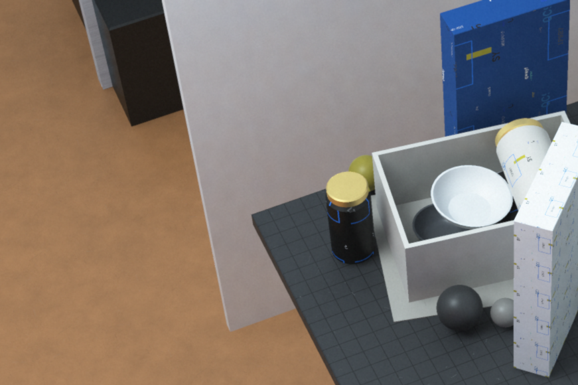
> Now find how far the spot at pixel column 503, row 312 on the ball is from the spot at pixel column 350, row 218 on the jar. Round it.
26 cm.
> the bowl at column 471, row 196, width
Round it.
12 cm.
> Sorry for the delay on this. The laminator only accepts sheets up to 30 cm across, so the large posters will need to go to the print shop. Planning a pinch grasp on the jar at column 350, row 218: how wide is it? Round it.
7 cm.
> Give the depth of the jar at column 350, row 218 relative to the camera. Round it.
248 cm.
